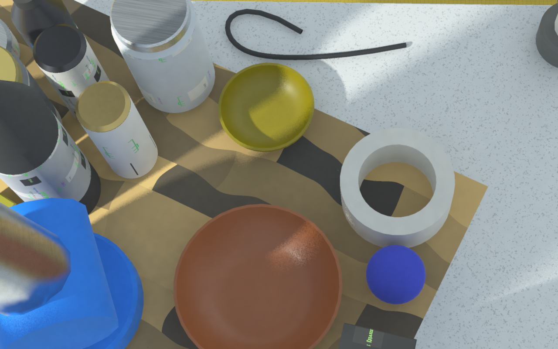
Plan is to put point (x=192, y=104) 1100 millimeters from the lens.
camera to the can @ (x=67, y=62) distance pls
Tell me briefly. Around 930 millimeters.
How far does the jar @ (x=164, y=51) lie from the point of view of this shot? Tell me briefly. Looks like 925 millimeters.
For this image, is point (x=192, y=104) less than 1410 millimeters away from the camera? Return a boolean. True
